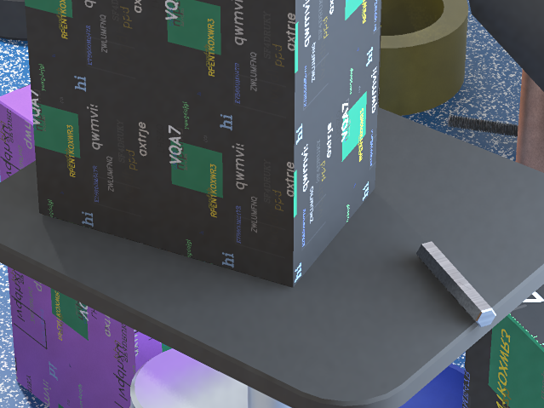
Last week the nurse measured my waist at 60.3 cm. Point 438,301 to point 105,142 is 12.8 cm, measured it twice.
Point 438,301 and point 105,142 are 12.8 cm apart.
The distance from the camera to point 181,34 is 74.6 cm.
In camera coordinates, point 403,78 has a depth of 151.8 cm.
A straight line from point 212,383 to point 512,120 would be 49.2 cm long.
